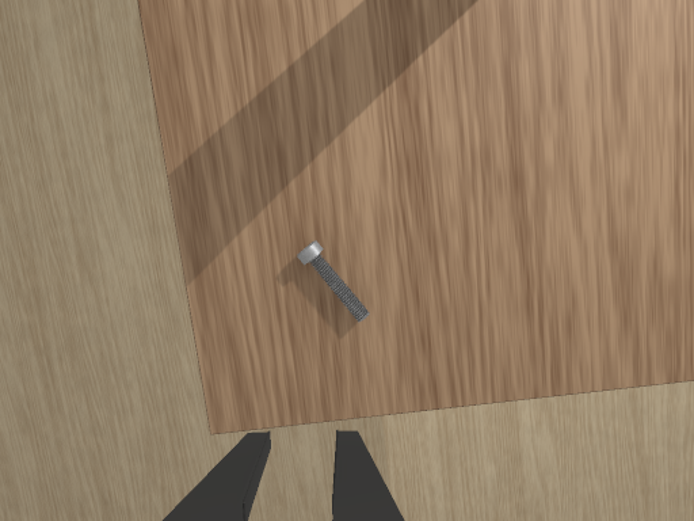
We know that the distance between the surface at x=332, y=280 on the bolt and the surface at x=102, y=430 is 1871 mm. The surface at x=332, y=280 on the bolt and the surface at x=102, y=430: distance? Based on your figure, 1871 mm.
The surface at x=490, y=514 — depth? 1935 mm from the camera.
